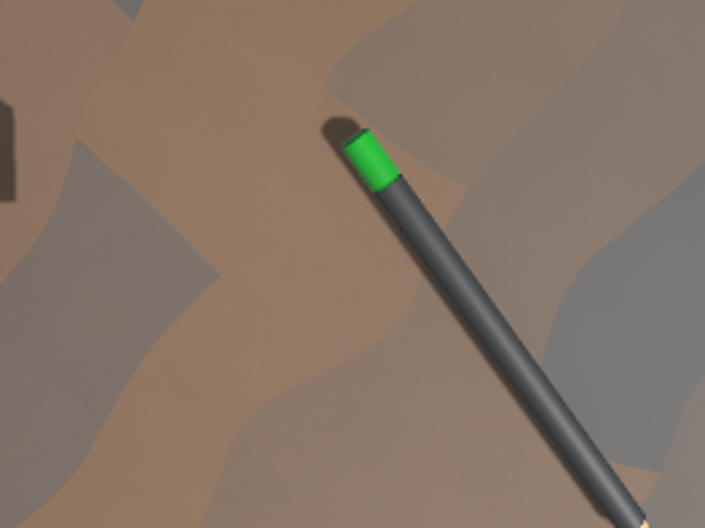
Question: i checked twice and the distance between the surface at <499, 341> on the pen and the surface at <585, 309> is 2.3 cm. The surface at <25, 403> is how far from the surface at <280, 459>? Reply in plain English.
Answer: Straight line: 5.9 cm.

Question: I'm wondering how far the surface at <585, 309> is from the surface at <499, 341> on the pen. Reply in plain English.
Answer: The stated value is 2.3 cm.

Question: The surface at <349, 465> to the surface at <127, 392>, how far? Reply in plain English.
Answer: I get 5.3 cm.

